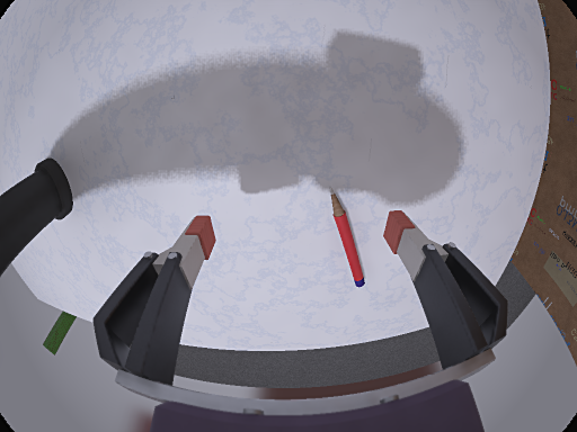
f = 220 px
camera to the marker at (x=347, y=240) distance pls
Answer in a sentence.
Seen from the camera, the marker at (x=347, y=240) lies at a depth of 19.2 centimetres.
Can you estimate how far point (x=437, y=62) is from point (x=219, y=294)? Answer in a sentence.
The vector from point (x=219, y=294) to point (x=437, y=62) has a length of 34 centimetres.
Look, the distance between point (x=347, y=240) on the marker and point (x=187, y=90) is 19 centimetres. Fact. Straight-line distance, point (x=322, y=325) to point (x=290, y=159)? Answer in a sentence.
The 3D distance between point (x=322, y=325) and point (x=290, y=159) comes to 25 centimetres.
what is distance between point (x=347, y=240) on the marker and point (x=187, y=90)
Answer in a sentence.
Between point (x=347, y=240) on the marker and point (x=187, y=90), the distance is 19 centimetres.
